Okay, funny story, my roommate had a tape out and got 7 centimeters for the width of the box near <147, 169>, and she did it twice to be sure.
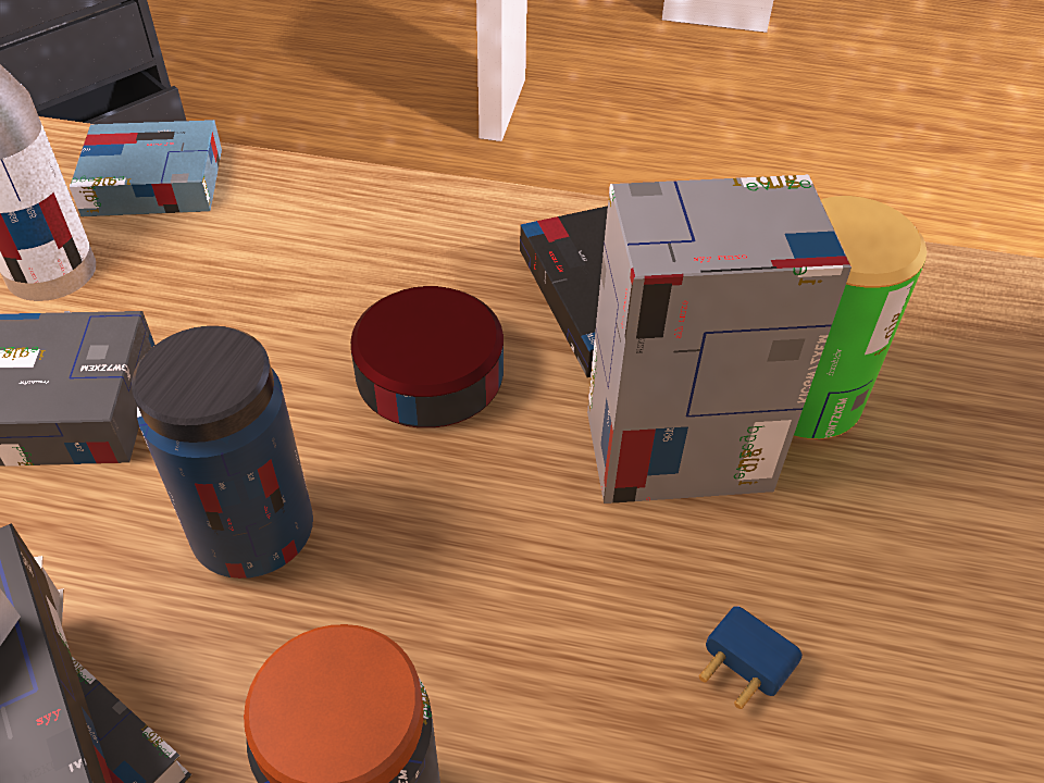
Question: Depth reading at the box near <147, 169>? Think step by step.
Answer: Actual span ≈ 7.0 cm (from the question)
Opposite edges: (76, 170), (218, 165)
Span in the image = √((218 − 76)² + (170 − 165)²) = 142 px
Focal length ≈ 1010 px
Depth = focal length × actual span / span in the image = 1010 × 7.0 / 142 = 49.8 cm
